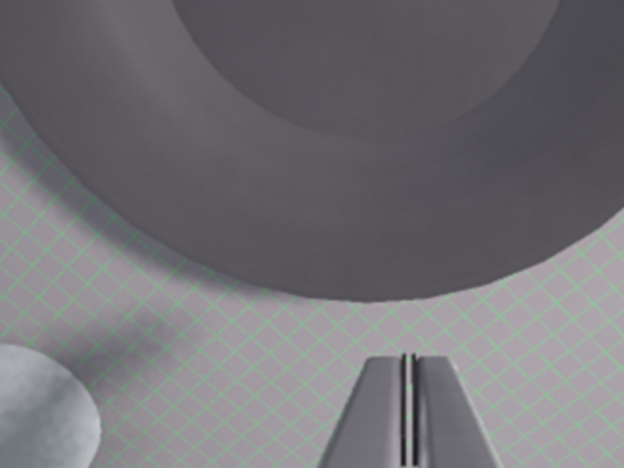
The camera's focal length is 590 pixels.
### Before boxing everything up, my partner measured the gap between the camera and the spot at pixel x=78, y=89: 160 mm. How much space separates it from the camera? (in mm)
160 mm

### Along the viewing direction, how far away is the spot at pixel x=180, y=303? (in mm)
Approx. 202 mm

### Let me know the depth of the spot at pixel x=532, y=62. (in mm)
Approx. 145 mm

